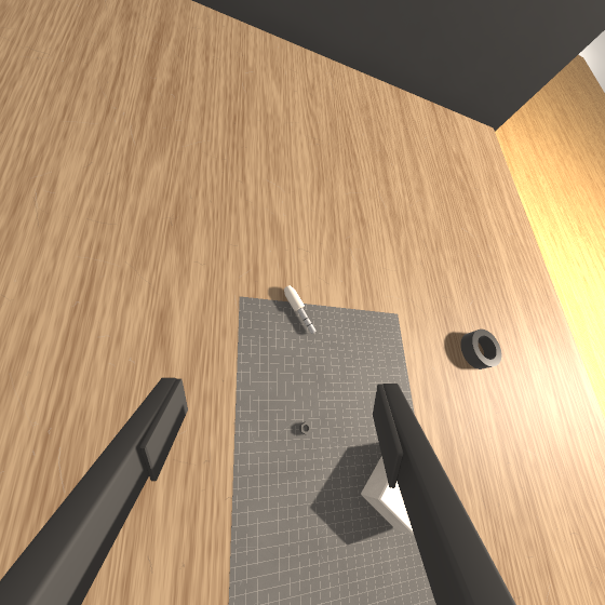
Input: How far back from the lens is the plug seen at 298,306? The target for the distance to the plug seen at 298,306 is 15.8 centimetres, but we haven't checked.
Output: 33.5 centimetres
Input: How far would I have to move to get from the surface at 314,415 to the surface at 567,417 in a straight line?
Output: 39.2 centimetres
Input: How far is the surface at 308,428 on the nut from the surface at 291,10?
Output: 60.5 centimetres
